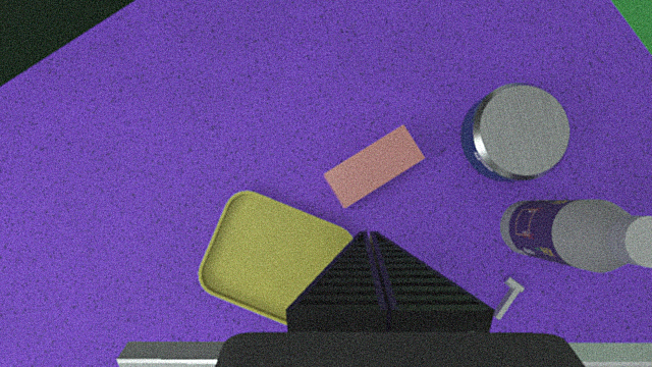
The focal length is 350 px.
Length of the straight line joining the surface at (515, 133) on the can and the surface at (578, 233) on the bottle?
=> 9.9 cm
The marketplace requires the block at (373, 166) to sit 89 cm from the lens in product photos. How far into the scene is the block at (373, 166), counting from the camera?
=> 30.1 cm
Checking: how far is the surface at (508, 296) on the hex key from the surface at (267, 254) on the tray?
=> 22.2 cm
